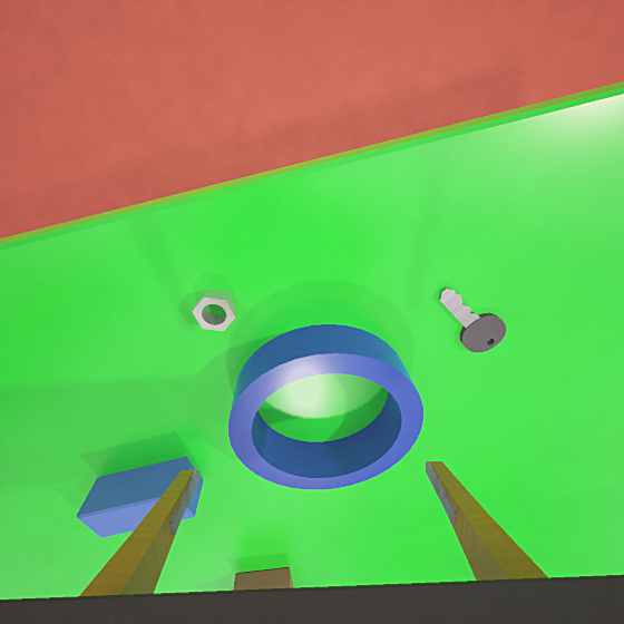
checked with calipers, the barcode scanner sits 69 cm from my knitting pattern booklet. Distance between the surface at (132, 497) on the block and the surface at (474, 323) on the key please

Roughly 21 cm.

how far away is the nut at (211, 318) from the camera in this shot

Roughly 14.5 cm.

